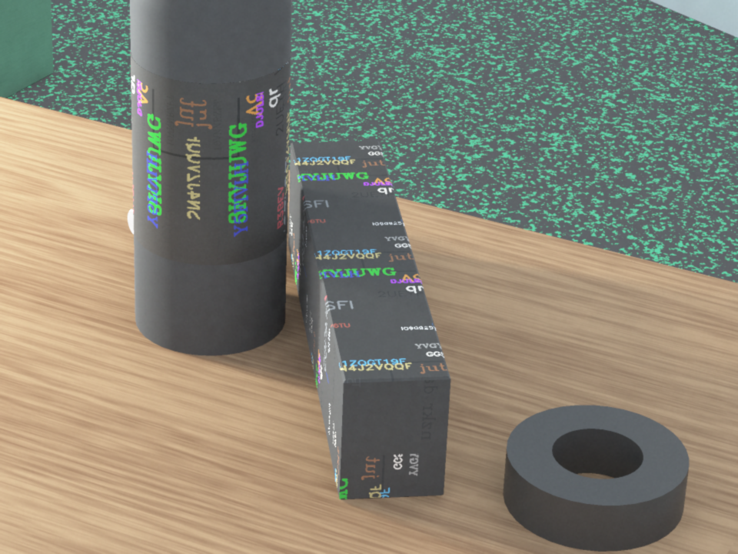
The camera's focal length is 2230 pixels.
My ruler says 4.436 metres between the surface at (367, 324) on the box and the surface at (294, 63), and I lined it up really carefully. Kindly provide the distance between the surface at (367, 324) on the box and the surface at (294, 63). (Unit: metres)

4.436 metres

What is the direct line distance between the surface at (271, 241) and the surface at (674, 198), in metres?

around 3.821 metres

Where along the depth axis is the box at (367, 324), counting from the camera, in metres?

around 0.988 metres

